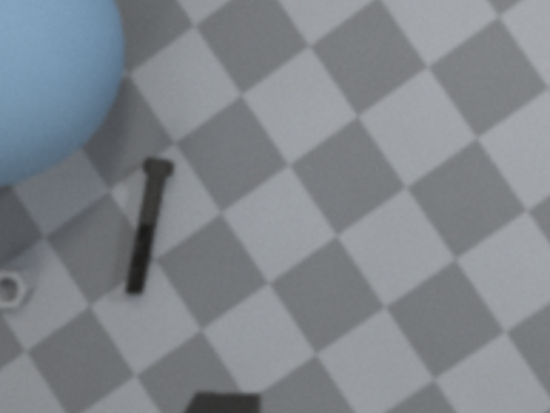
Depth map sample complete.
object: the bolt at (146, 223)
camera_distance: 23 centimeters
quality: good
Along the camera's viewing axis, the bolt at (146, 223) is 23 centimeters out.
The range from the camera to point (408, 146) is 21.1 centimeters.
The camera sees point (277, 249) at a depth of 22.6 centimeters.
